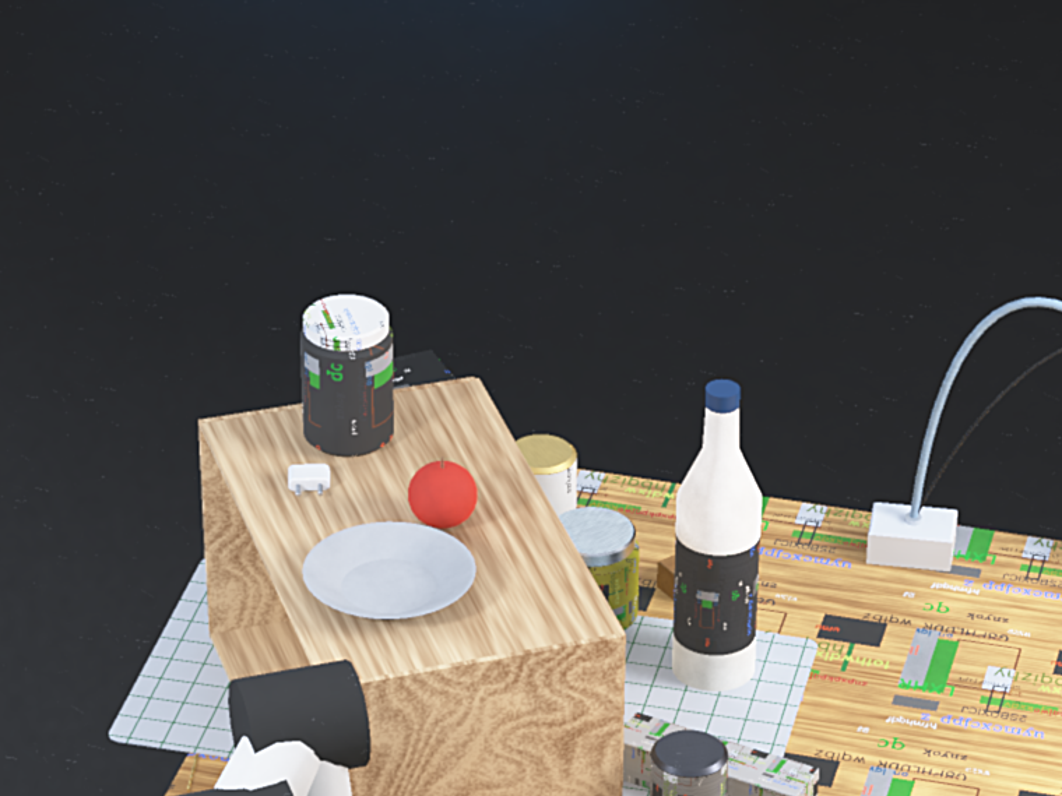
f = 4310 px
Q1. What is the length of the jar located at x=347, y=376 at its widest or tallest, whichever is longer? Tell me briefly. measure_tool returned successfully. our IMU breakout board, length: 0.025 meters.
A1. It measures roughly 0.14 meters.

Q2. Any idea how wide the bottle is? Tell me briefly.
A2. The bottle: about 0.07 meters.

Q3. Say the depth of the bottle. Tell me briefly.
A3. It's 3.84 meters away.

